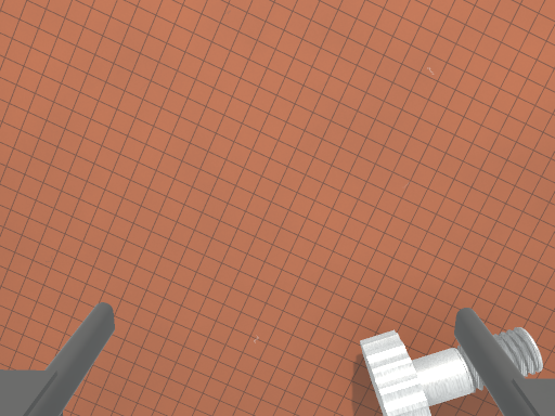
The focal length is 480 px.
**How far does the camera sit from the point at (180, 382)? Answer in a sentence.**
Measured from the camera, the point at (180, 382) is 23.2 centimeters away.

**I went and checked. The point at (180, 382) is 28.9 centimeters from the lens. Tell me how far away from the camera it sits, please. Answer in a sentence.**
Relative to the camera, the point at (180, 382) sits at a depth of 28.9 centimeters.

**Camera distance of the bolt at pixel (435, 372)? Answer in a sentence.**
The depth at the bolt at pixel (435, 372) is 24.8 centimeters.

